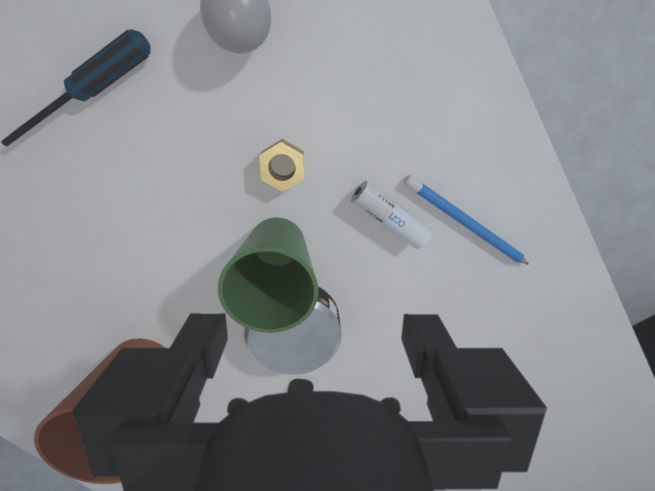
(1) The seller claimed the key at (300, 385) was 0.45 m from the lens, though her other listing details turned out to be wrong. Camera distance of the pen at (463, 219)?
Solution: 0.304 m
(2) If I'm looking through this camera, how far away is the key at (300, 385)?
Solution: 0.381 m
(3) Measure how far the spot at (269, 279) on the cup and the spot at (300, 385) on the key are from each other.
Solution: 0.144 m
